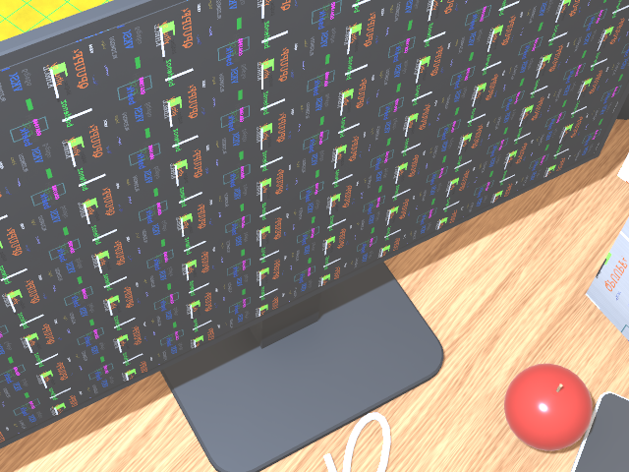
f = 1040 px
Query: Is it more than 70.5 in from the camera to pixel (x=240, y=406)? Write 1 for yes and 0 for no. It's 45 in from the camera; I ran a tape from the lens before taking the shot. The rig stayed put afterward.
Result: 0.
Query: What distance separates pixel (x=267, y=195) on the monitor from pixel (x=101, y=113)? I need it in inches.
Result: 9 in.
